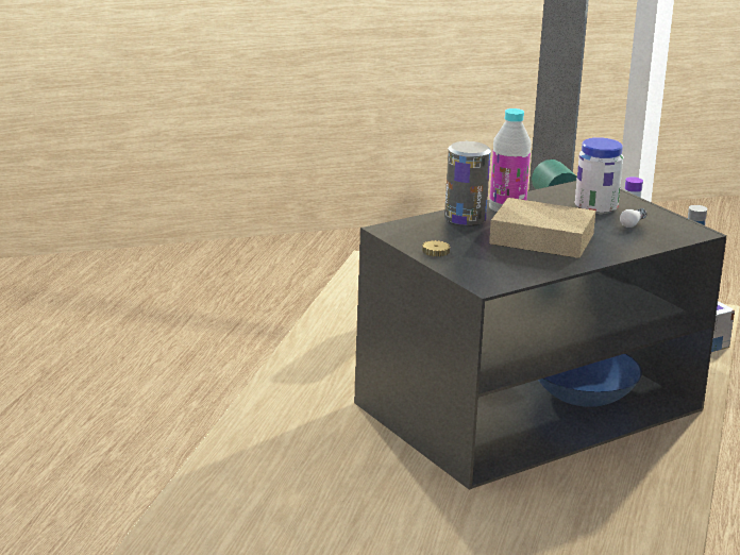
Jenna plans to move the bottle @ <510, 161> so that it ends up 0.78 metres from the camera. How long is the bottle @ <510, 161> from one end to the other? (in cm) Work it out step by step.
Depth ≈ 235.4 cm
Endpoints: (508, 198), (514, 109)
Size in the image = √((514 - 508)² + (198 - 109)²) = 89 px
Focal length ≈ 1480 px
True size = depth × size in the image / focal length = 235.4 × 89 / 1480 = 14.2 cm
